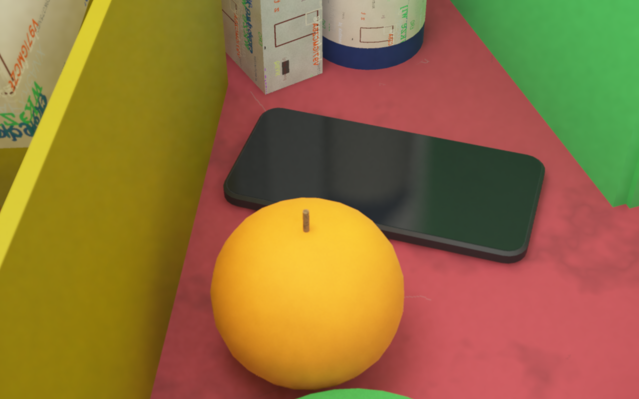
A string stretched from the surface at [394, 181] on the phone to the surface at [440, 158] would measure 3 cm.
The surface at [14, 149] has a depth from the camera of 54.4 cm.
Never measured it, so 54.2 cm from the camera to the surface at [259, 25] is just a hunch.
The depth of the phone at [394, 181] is 51.7 cm.
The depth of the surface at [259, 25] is 55.1 cm.
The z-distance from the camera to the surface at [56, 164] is 29.8 cm.
